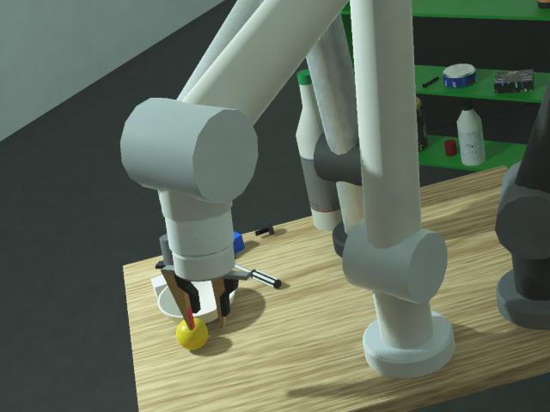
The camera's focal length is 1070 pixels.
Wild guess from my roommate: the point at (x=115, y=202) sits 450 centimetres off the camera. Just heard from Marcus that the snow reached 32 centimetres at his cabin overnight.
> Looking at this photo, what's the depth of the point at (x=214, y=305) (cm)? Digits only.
182.6
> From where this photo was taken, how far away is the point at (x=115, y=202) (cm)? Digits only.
402.2
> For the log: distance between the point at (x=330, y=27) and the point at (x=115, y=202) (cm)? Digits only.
246.8
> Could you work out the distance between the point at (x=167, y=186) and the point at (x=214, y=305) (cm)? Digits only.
69
